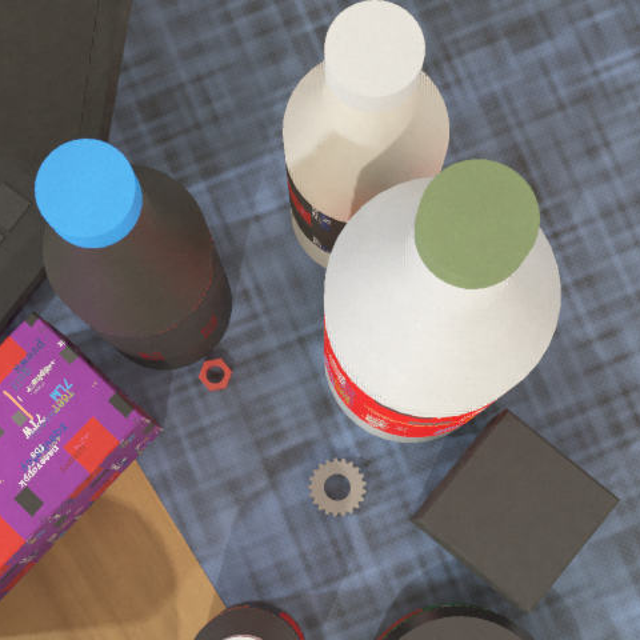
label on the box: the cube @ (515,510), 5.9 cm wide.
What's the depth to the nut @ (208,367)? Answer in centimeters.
Depth: 66.4 cm.
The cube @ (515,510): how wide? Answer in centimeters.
5.9 cm
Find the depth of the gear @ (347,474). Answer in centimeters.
Depth: 65.5 cm.
